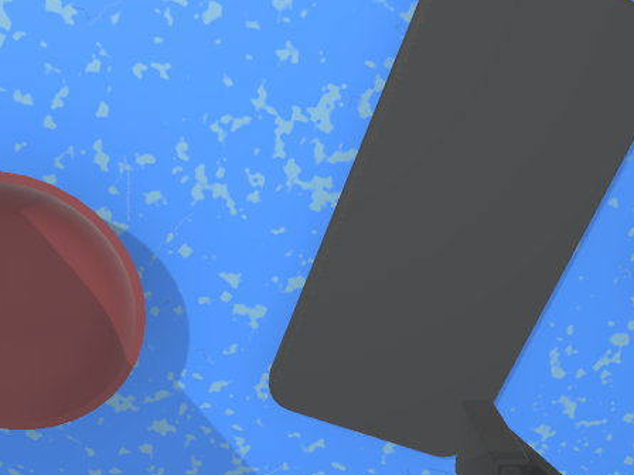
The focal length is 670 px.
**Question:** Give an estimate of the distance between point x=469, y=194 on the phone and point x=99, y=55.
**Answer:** 4.8 inches

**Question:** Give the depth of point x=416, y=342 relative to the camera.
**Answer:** 8.9 inches

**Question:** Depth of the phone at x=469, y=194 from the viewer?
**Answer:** 8.4 inches

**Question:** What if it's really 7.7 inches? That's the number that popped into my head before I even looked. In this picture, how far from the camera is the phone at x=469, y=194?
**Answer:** 8.4 inches

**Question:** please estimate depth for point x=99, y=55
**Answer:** 7.9 inches

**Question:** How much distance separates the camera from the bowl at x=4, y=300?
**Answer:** 8.5 inches

